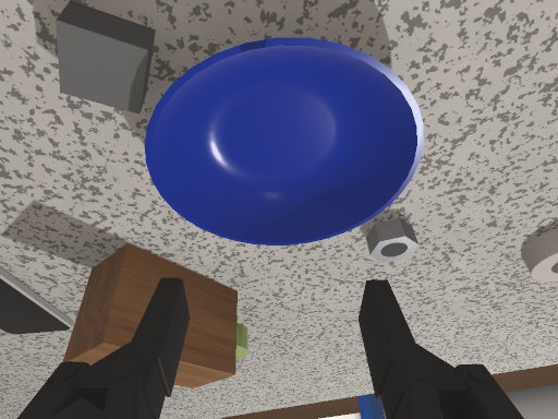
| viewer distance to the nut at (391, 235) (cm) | 26.9 |
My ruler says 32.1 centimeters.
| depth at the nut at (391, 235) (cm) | 32.1 |
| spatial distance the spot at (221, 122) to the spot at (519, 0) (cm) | 17.5 |
